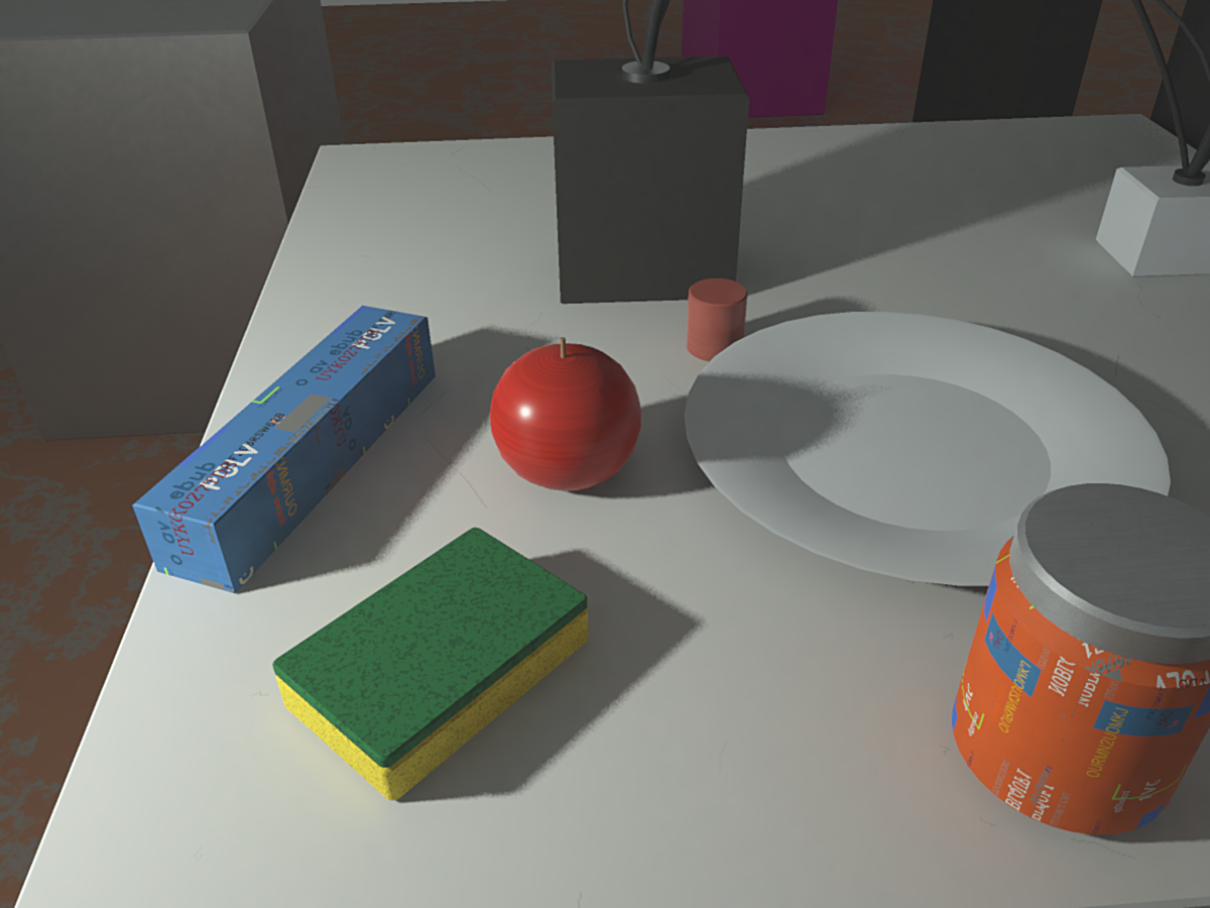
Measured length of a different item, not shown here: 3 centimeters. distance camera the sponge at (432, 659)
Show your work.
Real span ≈ 10.8 cm
Edge pixels: (323, 740), (535, 563)
Span in pixels = √((535 - 323)² + (740 - 563)²) = 276 px
Focal length ≈ 1020 px
Depth = focal length · real span / span in pixels = 1020 · 10.8 / 276 = 39.9 cm
